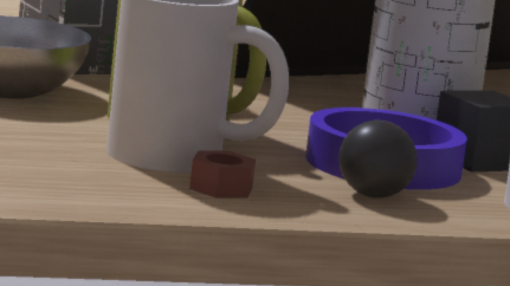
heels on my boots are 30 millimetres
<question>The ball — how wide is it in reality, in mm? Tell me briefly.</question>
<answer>42 millimetres</answer>
